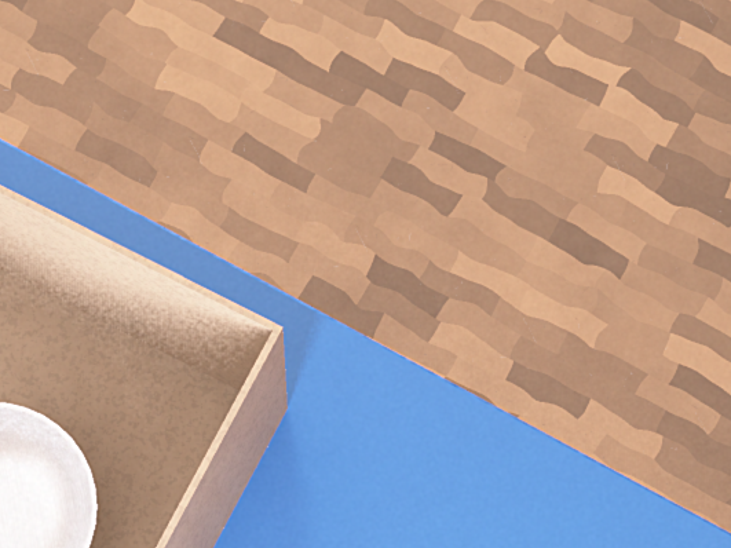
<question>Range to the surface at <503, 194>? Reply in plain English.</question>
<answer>Approximately 3.16 m.</answer>
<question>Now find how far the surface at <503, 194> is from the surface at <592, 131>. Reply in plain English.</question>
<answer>That's roughly 0.11 m.</answer>
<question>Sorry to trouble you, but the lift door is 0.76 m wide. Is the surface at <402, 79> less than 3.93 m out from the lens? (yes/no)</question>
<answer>Yes</answer>
